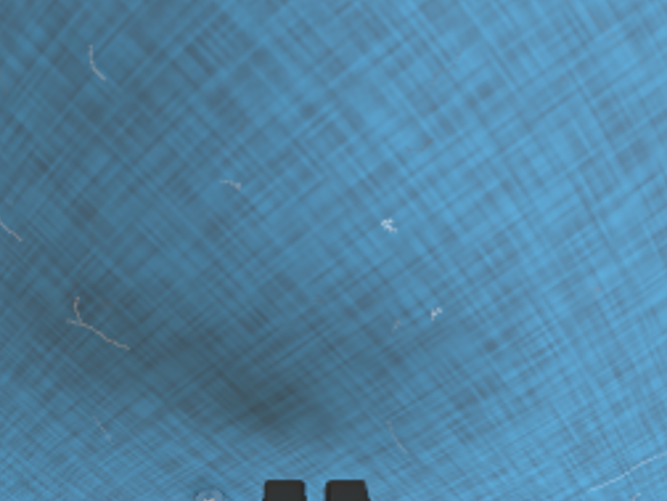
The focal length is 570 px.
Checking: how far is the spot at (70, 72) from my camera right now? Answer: ~116 millimetres
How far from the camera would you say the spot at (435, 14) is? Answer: ~111 millimetres
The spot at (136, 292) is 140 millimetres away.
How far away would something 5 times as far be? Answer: 700 millimetres
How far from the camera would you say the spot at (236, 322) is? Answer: ~143 millimetres
